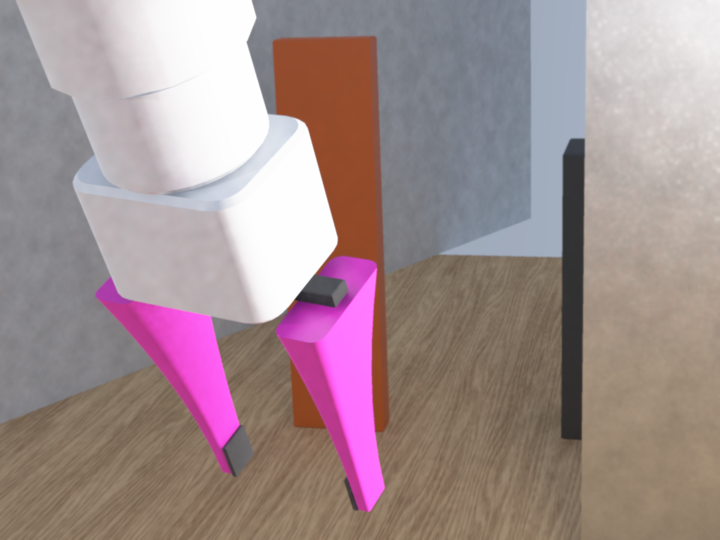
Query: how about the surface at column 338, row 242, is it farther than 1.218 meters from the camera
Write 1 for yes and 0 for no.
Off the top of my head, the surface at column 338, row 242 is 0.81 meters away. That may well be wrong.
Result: 1.
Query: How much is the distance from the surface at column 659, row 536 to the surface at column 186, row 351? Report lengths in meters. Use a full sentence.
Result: The direct distance between the surface at column 659, row 536 and the surface at column 186, row 351 works out to 1.839 meters.
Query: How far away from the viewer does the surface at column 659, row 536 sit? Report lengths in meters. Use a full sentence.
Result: The surface at column 659, row 536 has a depth from the camera of 2.17 meters.
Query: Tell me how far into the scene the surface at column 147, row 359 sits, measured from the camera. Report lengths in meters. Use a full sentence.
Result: The distance between the lens and the surface at column 147, row 359 is 3.441 meters.
